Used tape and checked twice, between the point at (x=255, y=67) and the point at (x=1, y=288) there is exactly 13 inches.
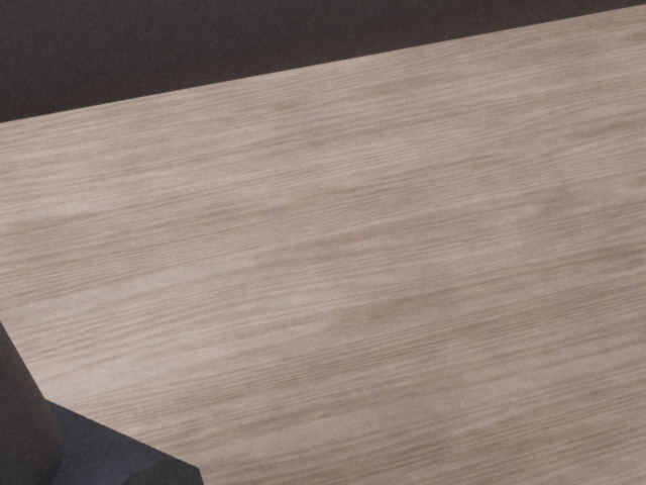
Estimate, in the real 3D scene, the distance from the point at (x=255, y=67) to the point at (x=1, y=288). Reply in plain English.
That's given as 13 inches.
